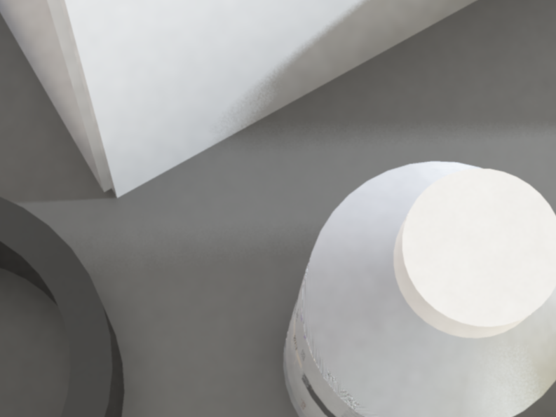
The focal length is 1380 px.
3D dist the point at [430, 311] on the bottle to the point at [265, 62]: 13.1 cm.
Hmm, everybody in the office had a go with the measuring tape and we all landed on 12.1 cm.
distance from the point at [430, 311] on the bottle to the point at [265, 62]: 12.1 cm.
